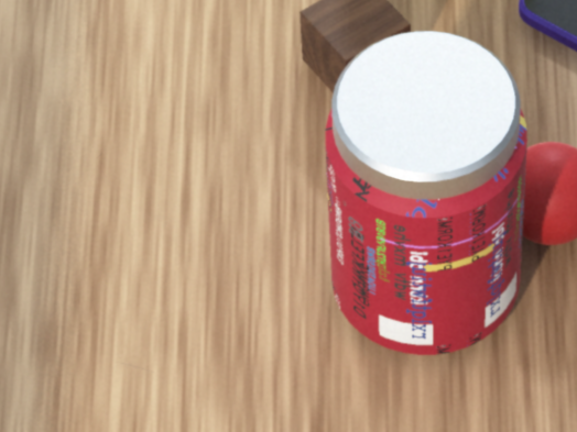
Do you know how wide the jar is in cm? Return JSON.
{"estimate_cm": 7}
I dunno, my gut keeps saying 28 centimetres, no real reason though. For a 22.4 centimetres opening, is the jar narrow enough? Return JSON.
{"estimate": true}
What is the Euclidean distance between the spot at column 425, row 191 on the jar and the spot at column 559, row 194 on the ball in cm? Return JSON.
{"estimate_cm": 10.2}
